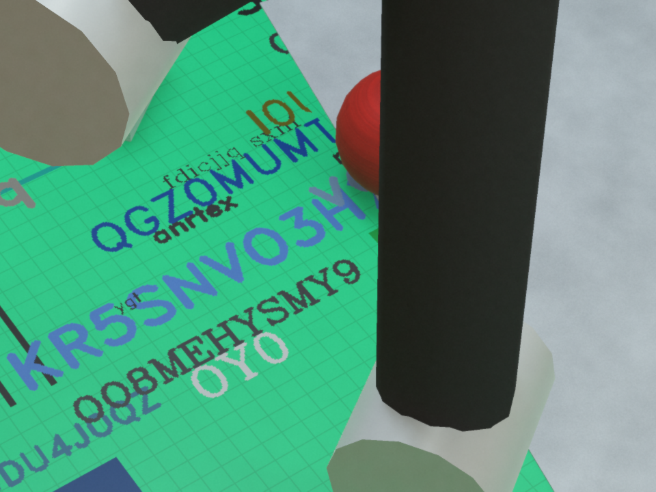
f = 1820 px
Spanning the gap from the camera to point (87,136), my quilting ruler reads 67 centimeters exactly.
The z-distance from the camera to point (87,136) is 67 centimeters.
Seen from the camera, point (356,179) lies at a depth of 119.5 centimeters.
